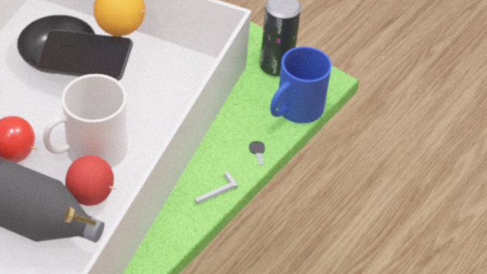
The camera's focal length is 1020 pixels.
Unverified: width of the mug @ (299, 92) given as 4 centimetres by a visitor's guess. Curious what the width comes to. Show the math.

Depth ~ 149.5 cm
Edge pixels: (279, 78), (327, 91)
Apparent size = sqrt((327 - 279)**2 + (91 - 78)**2) = 50 px
Real size = depth * apparent size / focal length = 149.5 * 50 / 1020 = 7.3 cm
